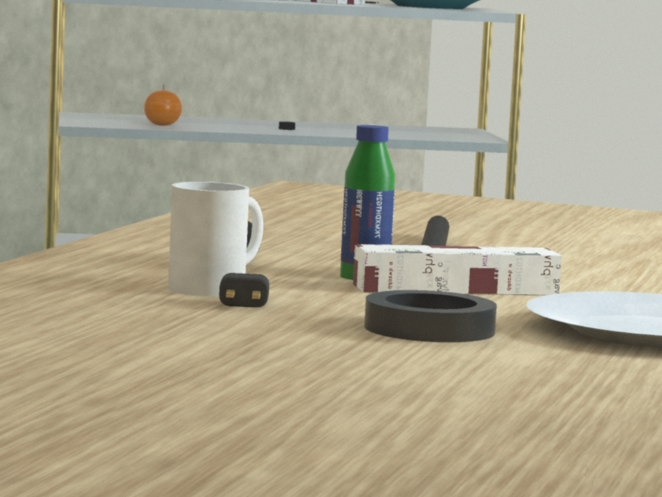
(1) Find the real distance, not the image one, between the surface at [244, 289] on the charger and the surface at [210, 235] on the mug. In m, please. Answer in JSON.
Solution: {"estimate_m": 0.07}
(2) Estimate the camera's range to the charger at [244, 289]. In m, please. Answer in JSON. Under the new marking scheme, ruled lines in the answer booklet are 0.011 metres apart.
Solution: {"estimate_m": 1.76}
